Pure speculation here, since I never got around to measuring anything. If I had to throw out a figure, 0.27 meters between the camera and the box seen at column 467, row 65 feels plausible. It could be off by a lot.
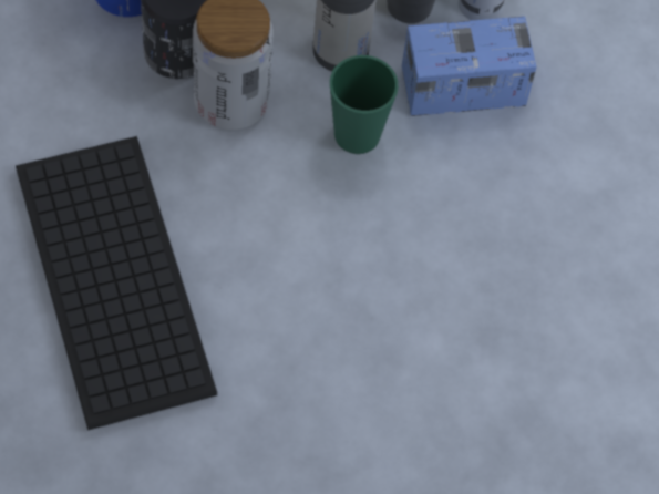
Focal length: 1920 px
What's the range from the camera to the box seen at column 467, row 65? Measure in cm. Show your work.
Actual size ≈ 13.7 cm
Opposite edges: (403, 71), (534, 60)
Apparent size = sqrt((534 - 403)^2 + (71 - 60)^2) = 131 px
Depth = focal length * actual size / apparent size = 1920 * 13.7 / 131 = 200.8 cm
